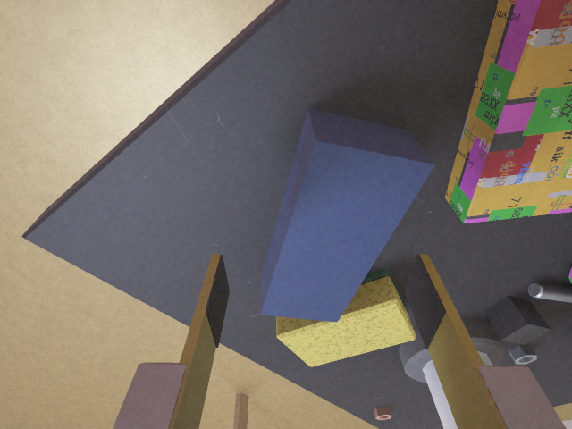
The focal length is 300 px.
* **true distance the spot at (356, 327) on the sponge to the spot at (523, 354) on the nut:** 20.8 centimeters
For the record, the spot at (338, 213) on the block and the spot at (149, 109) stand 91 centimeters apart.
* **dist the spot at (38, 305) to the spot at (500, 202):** 190.3 centimeters
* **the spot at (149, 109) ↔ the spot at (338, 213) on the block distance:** 91 centimeters
